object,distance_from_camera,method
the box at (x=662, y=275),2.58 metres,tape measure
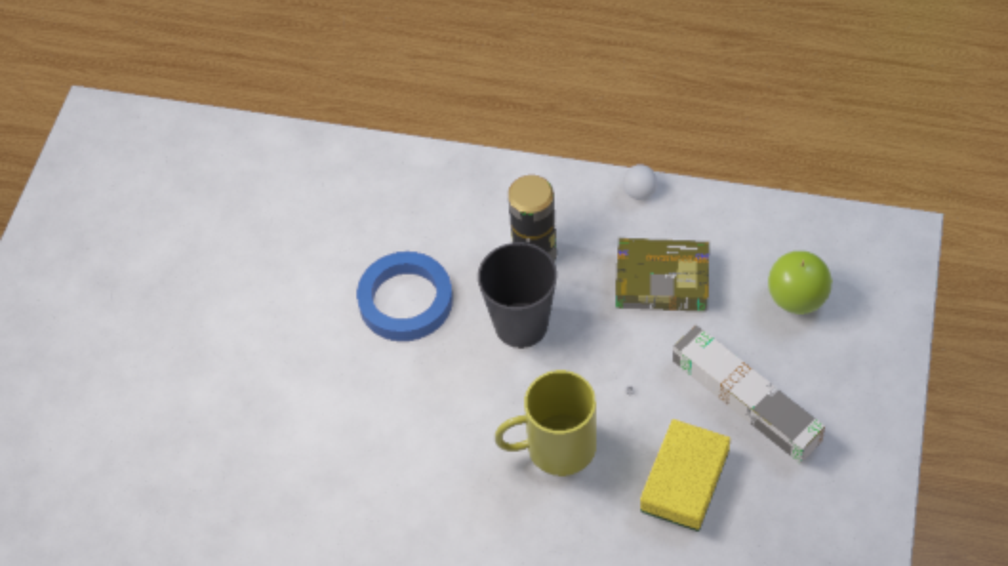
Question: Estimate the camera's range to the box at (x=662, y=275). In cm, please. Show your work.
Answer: Depth ≈ 258.0 cm (your figure)
So the depth is 258.0 cm.
